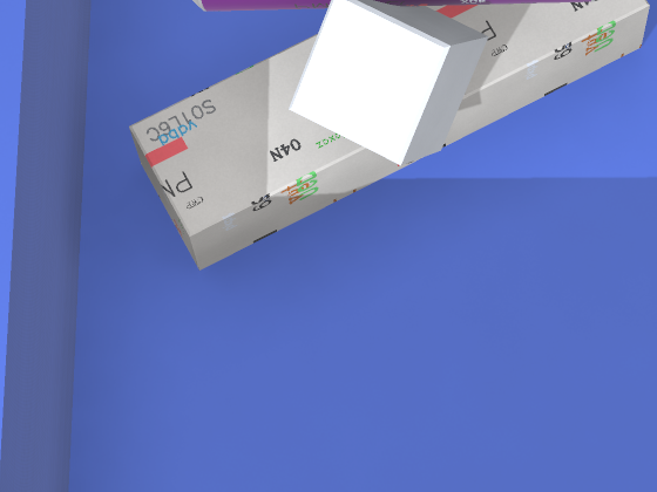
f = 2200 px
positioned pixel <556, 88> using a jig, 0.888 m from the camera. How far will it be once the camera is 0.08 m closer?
0.808 m
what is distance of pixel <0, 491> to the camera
0.709 m
